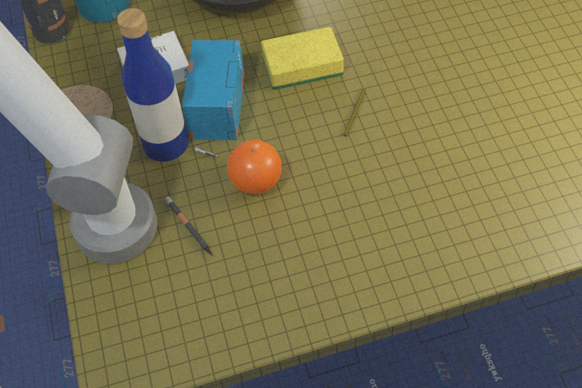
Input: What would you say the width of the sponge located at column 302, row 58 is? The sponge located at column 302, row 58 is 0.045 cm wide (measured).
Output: 0.045 cm can't be right. It looks like about 7.2 cm.
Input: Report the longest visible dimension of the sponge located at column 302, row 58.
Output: 10.6 cm
